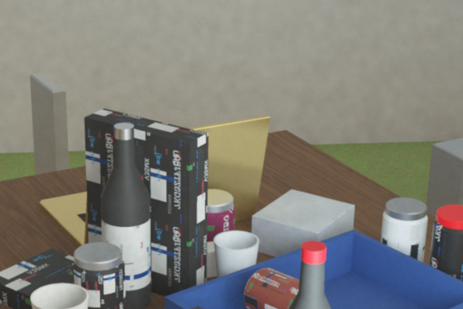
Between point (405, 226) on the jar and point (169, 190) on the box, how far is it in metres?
0.41 m

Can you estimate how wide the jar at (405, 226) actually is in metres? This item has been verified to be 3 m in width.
That 3 m doesn't fit this picture. I'd estimate 0.07 m.

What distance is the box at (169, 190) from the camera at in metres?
1.84 m

